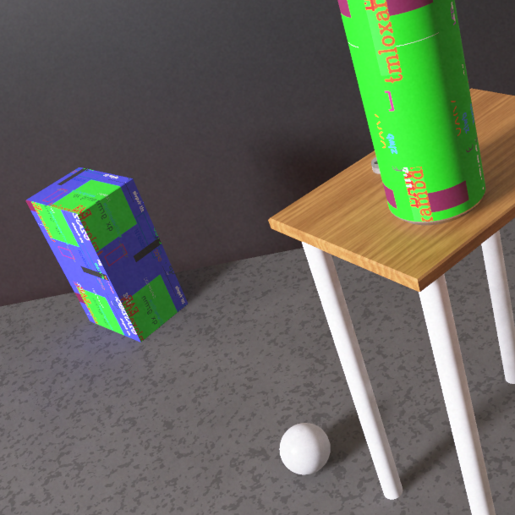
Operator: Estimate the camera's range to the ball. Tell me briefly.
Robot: Estimated at 614 millimeters.
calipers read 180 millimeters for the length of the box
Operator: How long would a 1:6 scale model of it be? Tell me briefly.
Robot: That would be 30 millimeters.
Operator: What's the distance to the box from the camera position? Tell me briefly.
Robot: It's 776 millimeters away.
